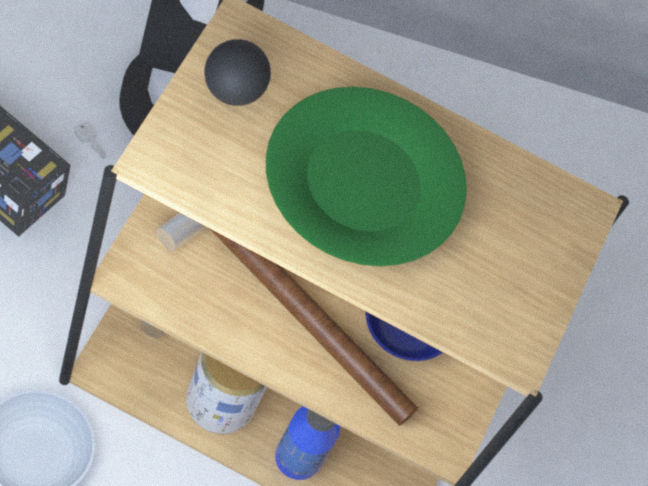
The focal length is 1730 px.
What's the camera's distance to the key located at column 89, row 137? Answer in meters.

1.95

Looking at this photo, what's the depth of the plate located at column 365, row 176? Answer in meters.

1.48

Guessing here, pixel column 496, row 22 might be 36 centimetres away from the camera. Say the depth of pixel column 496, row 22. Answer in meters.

2.24

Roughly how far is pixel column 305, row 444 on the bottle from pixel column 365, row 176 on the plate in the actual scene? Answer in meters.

0.36

